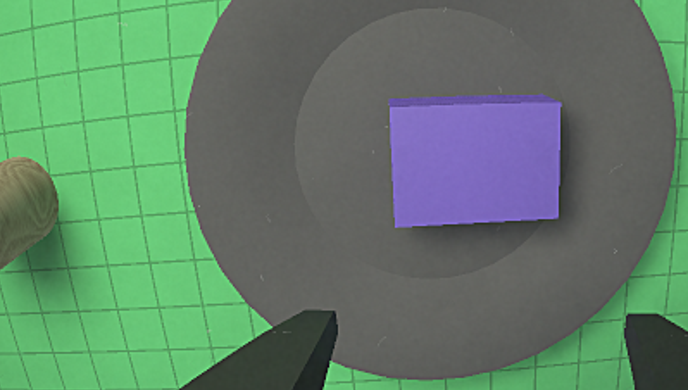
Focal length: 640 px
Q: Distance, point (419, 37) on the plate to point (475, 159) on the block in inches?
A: About 2.4 in
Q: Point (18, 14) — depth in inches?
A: About 11.2 in
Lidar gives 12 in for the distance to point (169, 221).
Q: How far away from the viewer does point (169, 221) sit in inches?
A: 12 in
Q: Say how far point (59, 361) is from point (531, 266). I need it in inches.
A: About 10.3 in
